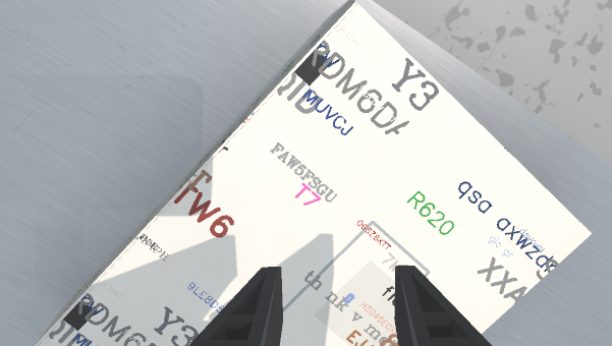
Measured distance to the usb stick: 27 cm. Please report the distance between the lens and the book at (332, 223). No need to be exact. 25 cm
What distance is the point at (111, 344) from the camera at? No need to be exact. 27 cm
